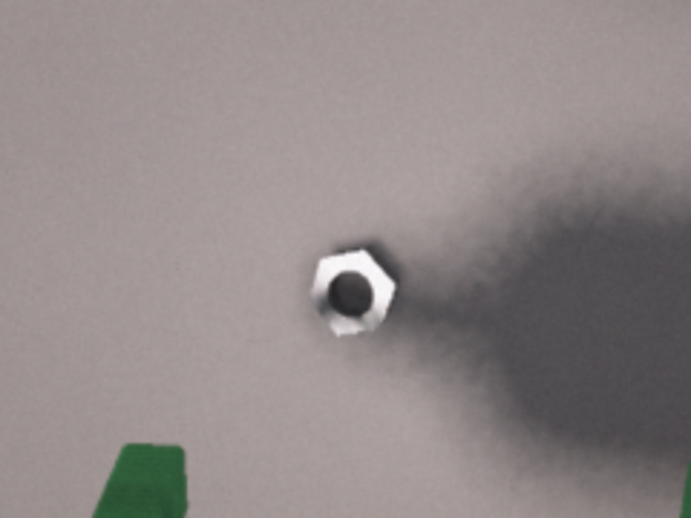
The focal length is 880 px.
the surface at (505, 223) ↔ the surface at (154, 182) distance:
8 centimetres.
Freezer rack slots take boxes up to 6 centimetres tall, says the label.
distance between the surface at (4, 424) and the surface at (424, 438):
10 centimetres.
